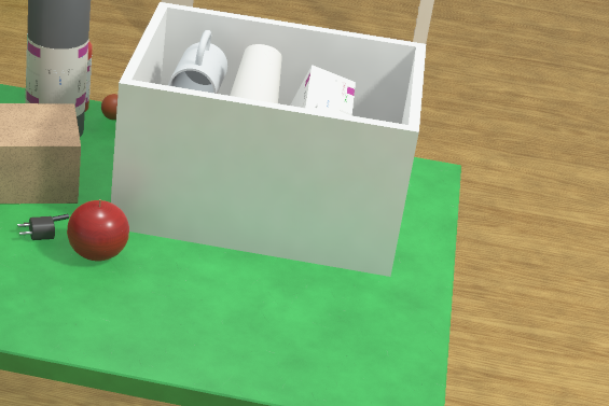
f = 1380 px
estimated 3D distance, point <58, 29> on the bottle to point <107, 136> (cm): 20
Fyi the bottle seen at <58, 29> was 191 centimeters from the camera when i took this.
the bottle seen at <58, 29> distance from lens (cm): 191
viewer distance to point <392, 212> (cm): 178
